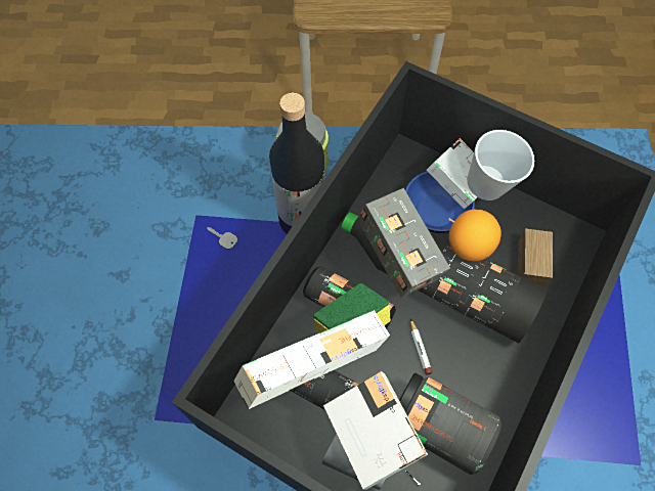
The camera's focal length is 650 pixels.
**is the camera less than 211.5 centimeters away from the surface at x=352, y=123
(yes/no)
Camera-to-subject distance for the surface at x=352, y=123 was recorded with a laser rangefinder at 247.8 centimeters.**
no

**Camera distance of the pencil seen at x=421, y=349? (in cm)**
108.1 centimeters

